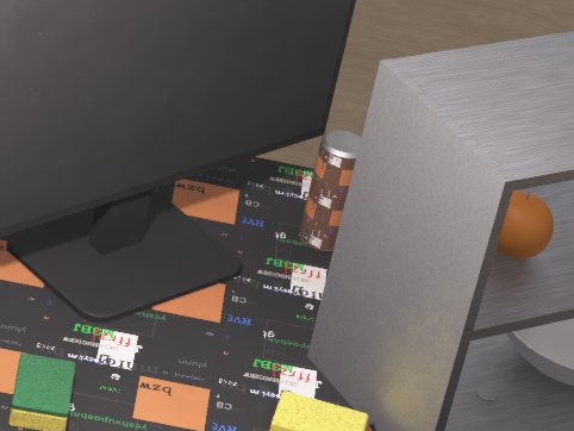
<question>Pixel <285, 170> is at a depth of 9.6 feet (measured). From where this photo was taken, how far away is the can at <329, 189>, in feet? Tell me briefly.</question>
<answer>9.1 feet.</answer>
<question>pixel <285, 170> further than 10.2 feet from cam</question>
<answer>No.</answer>
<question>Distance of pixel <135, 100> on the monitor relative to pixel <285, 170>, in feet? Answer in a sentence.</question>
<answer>I get 1.1 feet.</answer>
